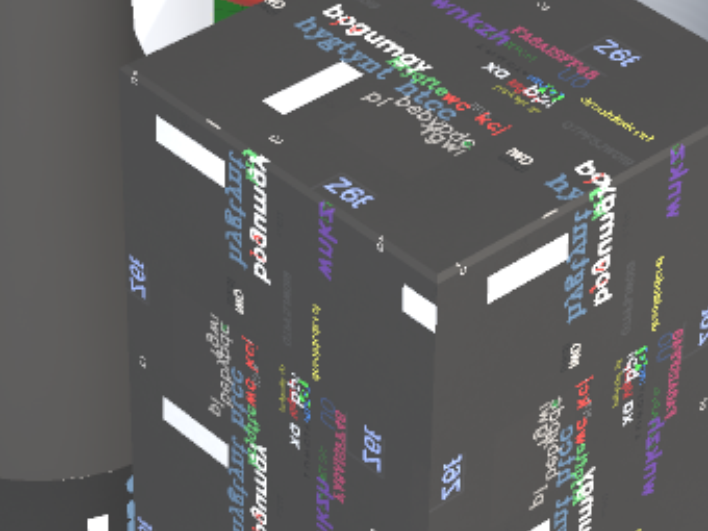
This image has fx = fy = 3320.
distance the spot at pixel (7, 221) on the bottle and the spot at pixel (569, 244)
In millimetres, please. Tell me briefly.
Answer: Close to 99mm.
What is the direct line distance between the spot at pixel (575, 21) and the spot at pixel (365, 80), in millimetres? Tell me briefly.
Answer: About 34mm apart.
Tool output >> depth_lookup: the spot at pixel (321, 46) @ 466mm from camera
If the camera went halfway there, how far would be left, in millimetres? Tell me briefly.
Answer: It works out to 233mm.
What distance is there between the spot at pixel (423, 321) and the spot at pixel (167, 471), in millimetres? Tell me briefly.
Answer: It comes to 82mm.
